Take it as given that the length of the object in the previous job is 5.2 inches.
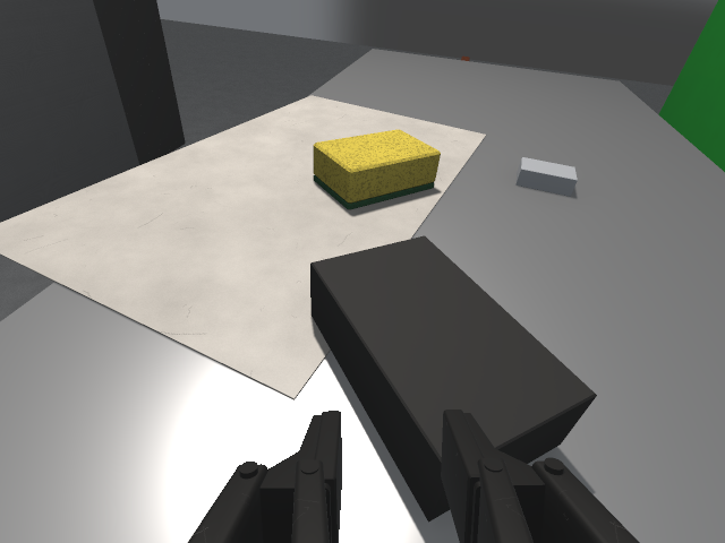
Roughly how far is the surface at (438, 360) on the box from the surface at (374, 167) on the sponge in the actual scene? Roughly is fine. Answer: roughly 8 inches
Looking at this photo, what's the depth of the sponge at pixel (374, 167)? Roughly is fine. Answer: roughly 13 inches
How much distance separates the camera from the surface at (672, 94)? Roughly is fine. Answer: roughly 34 inches
